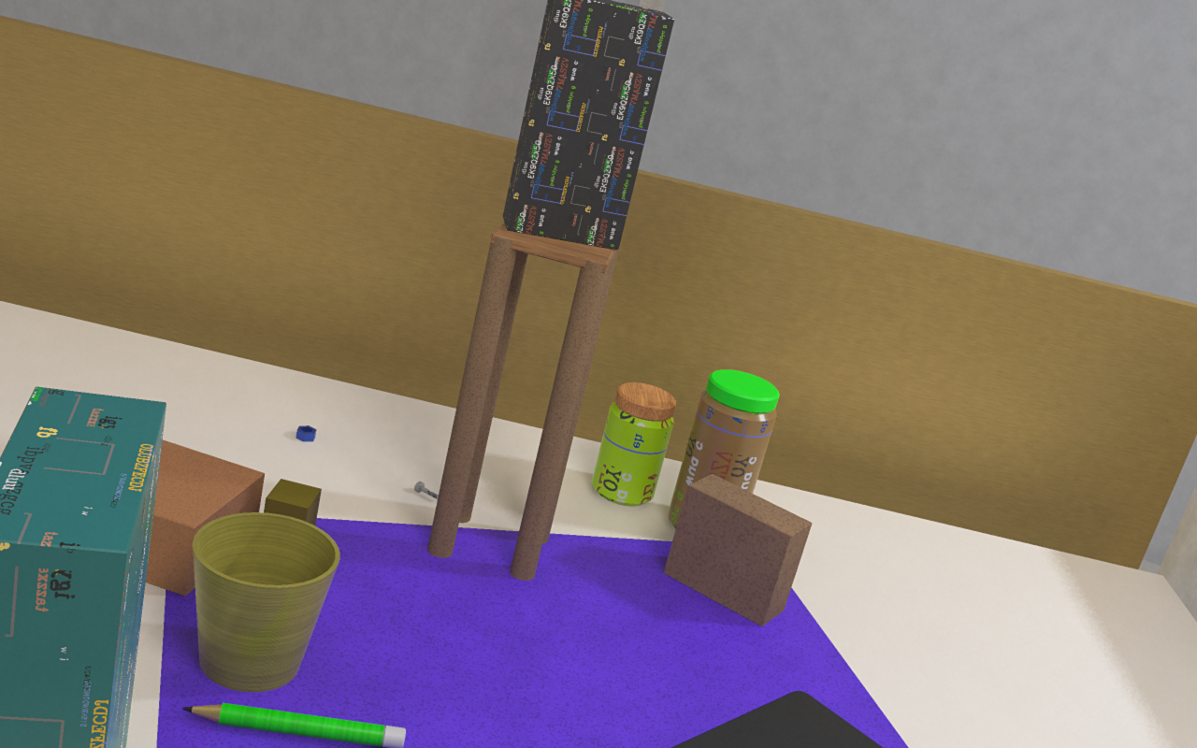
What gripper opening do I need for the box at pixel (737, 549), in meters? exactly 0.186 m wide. 0.186
